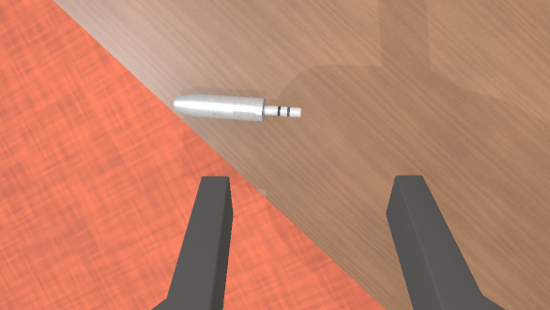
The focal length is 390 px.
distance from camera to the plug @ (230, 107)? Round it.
Around 14 cm
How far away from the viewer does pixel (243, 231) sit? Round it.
Around 16 cm
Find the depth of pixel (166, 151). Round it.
Around 16 cm
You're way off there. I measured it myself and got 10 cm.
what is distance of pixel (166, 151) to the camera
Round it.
10 cm
